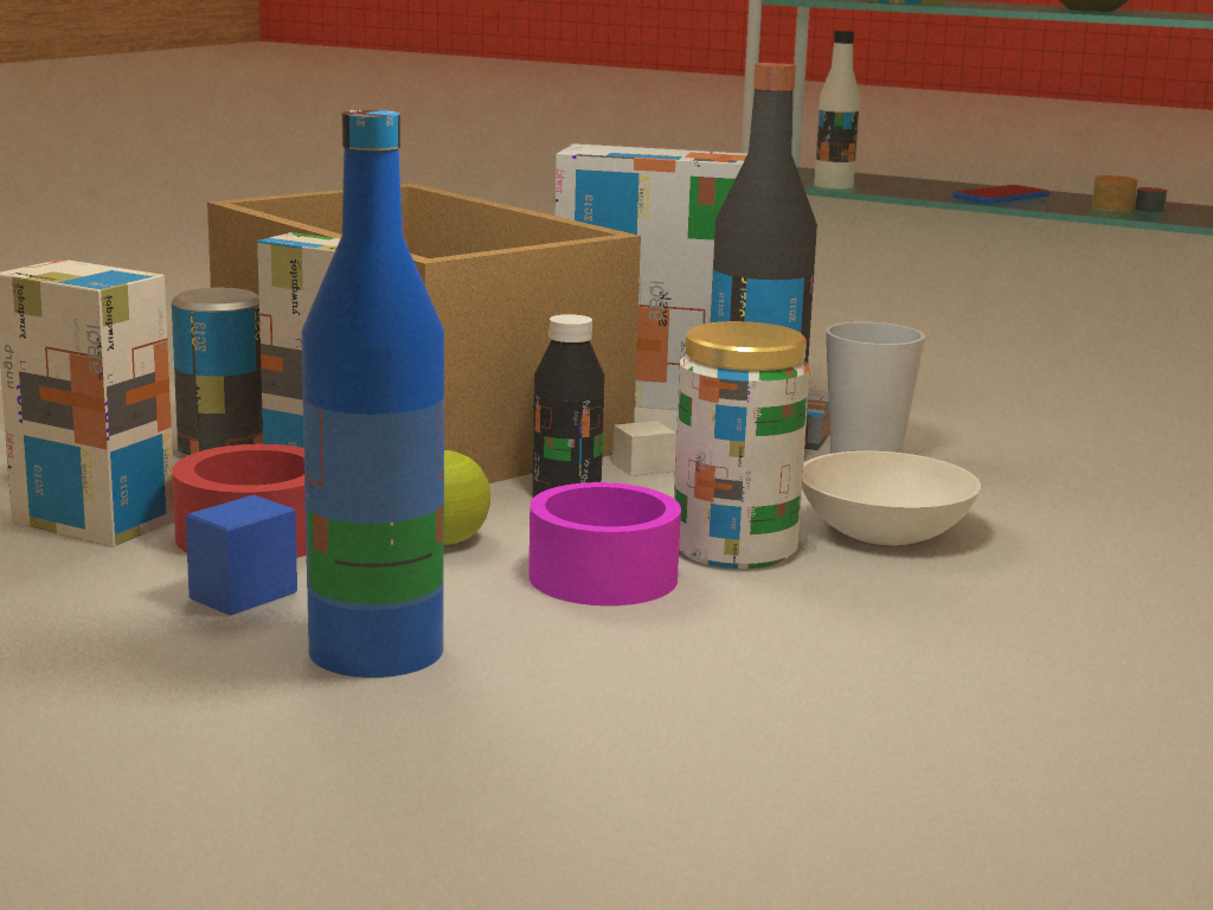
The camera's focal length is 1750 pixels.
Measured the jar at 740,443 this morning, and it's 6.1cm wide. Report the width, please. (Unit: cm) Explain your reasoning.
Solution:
Real span = 6.1 cm (as stated)
There's nothing to calculate: the width is 6.1 cm.
